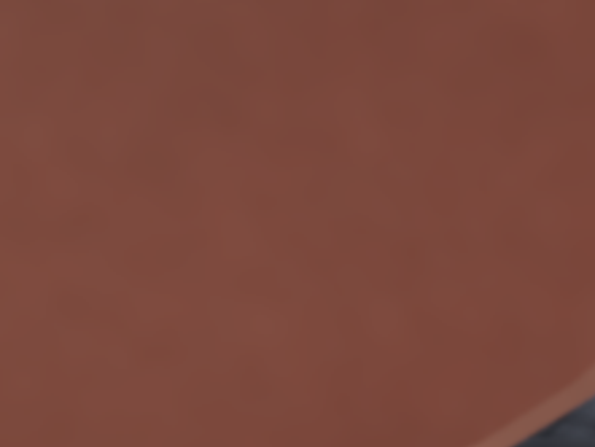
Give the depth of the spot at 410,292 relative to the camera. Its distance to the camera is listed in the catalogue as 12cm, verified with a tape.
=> No need to estimate: it's 12cm.
